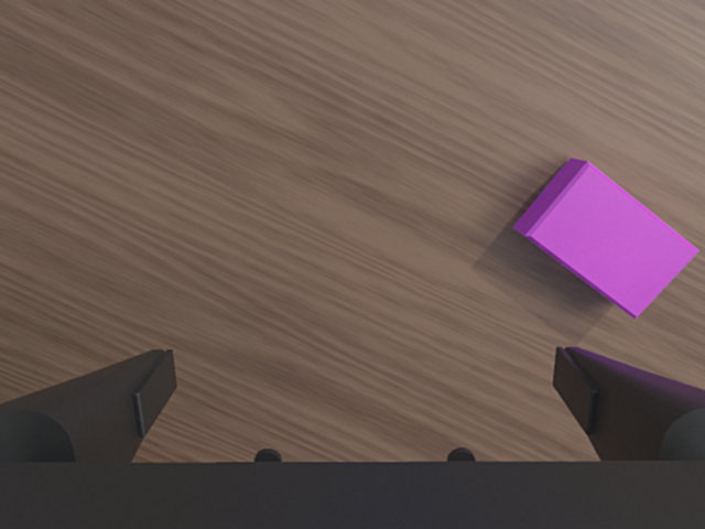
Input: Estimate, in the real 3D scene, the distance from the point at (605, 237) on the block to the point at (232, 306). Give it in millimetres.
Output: 150
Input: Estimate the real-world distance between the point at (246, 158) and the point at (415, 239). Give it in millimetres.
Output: 75
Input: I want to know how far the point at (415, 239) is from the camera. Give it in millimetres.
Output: 219
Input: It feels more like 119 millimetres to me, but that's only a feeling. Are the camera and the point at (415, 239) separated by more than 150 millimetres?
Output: Yes.
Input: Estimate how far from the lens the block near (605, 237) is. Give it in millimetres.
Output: 199
